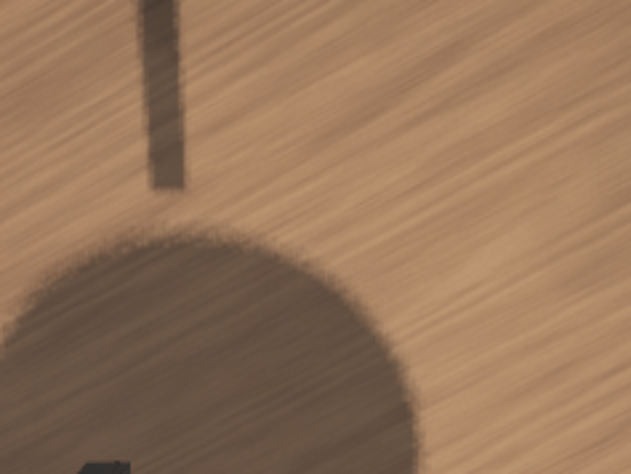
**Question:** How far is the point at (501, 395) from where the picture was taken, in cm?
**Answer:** 20.3

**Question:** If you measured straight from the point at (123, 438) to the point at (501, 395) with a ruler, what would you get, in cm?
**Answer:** 7.2

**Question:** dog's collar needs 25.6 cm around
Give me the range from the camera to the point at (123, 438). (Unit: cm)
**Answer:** 21.2

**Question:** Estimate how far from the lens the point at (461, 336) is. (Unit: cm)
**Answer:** 20.2

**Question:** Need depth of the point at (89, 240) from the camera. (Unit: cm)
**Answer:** 20.6

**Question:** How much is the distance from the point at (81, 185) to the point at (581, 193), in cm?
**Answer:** 9.1

